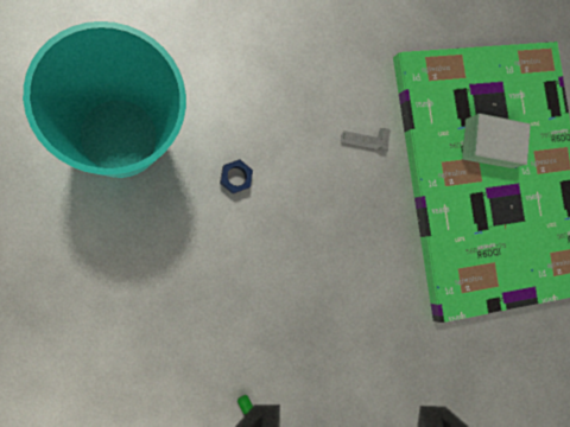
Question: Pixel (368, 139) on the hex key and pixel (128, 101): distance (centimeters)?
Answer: 16

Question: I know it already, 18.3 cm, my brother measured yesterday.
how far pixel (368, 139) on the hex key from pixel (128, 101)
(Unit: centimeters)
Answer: 18.3

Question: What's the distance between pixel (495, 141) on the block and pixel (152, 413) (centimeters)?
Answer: 32.7

